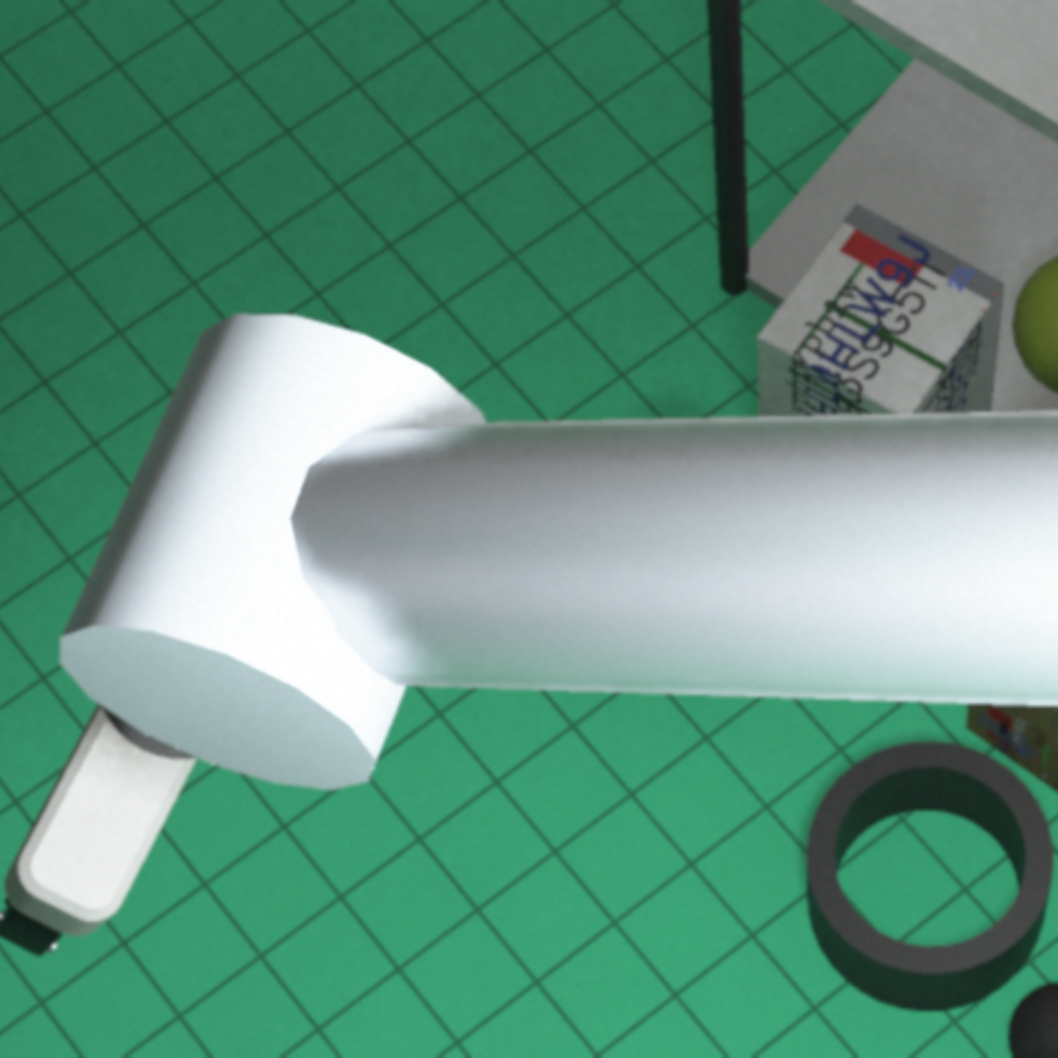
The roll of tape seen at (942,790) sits 4.3 feet from the camera.
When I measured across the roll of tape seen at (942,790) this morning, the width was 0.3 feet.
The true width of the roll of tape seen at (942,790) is 0.3 feet.
